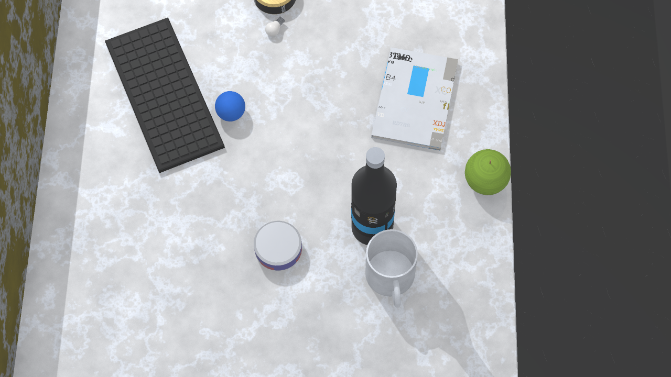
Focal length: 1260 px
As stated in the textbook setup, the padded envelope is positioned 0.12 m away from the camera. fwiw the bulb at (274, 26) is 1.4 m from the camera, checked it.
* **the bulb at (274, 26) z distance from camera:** 1.4 m.
